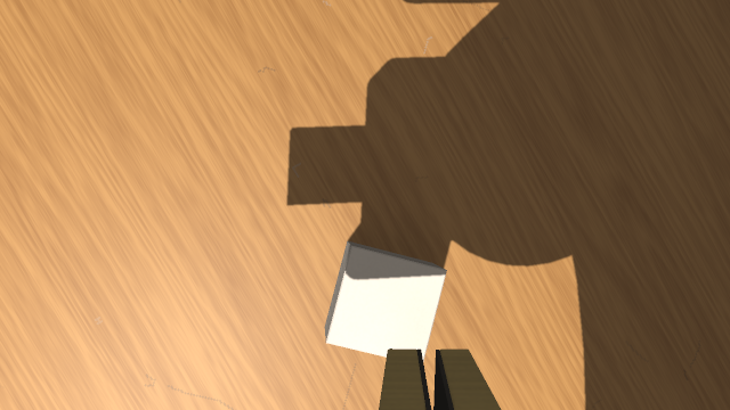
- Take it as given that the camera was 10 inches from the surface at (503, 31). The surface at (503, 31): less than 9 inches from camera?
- no
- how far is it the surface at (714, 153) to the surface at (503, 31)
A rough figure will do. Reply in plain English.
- The vector from the surface at (714, 153) to the surface at (503, 31) has a length of 5 inches.
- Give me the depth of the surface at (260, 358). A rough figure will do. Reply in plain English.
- The depth of the surface at (260, 358) is 10 inches.
